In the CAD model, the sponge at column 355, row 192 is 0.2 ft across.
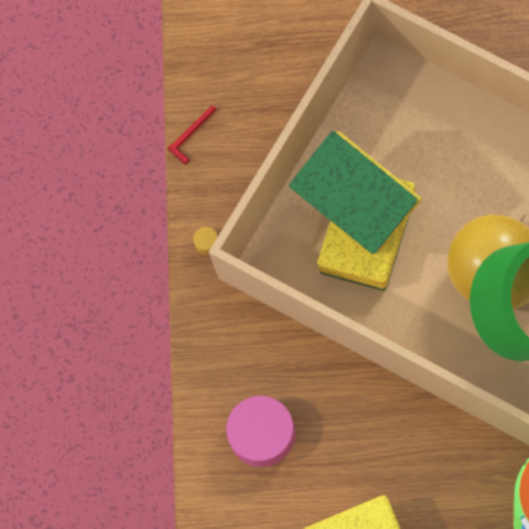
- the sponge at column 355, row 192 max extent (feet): 0.3
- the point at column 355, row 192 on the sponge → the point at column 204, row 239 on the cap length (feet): 0.5
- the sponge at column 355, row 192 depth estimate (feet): 6.3
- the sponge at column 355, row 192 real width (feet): 0.2
